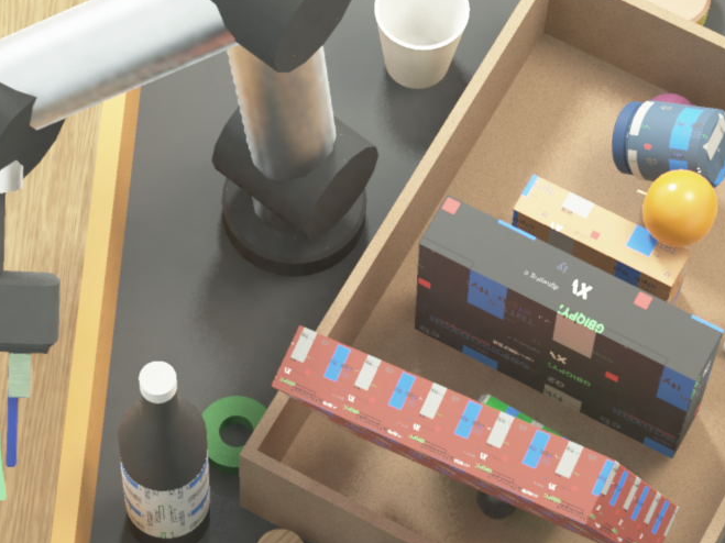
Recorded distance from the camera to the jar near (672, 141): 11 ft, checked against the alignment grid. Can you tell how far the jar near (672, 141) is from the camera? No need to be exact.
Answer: The depth is 11 ft.
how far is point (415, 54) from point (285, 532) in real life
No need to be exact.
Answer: Straight line: 2 ft.
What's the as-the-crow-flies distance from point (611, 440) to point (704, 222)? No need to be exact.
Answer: 1 ft
